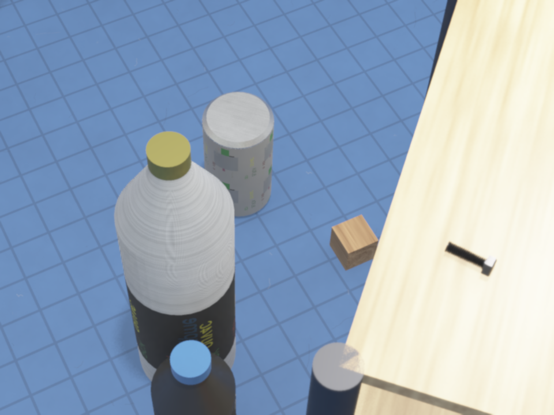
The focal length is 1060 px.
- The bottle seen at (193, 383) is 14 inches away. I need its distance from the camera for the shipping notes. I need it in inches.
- 14 inches
